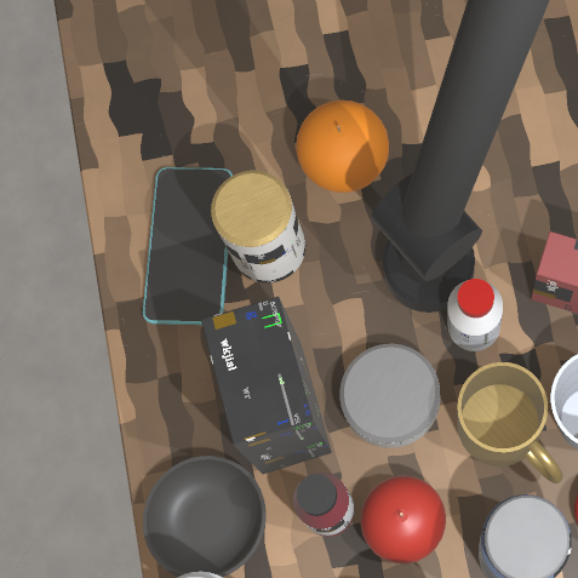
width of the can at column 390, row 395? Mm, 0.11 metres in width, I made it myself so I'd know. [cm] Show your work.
True span = 11.0 cm (as stated)
No estimate is needed, so the answer is 11.0 cm.
